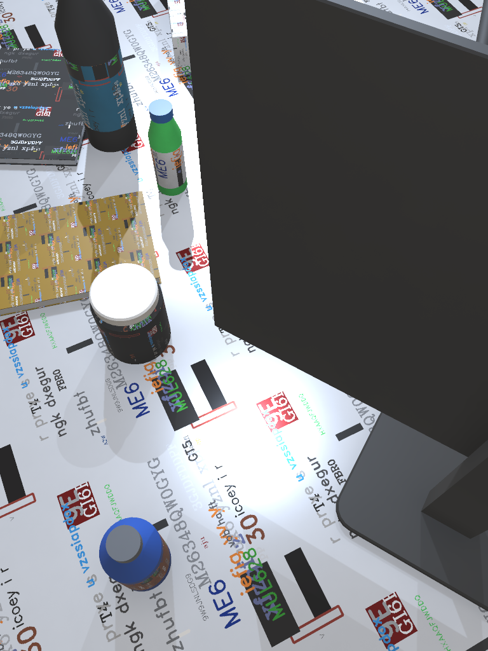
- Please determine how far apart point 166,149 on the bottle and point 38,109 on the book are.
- ~28.5 cm
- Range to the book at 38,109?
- ~92.5 cm
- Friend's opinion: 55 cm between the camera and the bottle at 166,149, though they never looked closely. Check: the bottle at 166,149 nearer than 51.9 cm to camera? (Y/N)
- N
